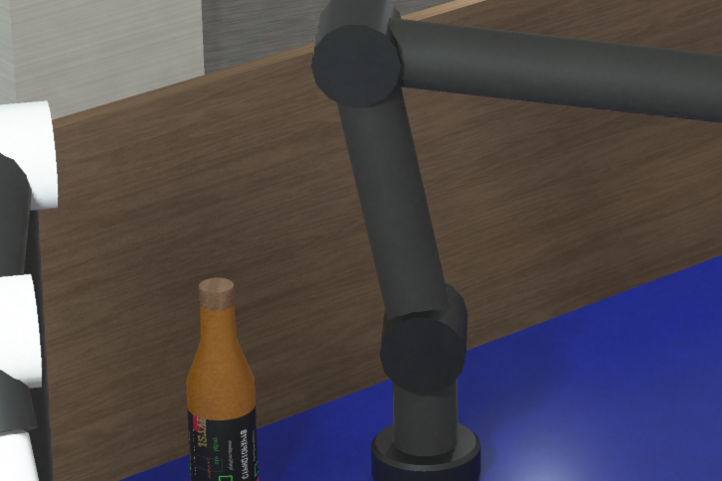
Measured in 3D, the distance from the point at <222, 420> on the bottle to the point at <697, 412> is 0.5 m.
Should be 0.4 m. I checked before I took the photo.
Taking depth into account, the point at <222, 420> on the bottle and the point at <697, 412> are 0.4 m apart.
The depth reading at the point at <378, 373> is 2.8 m.
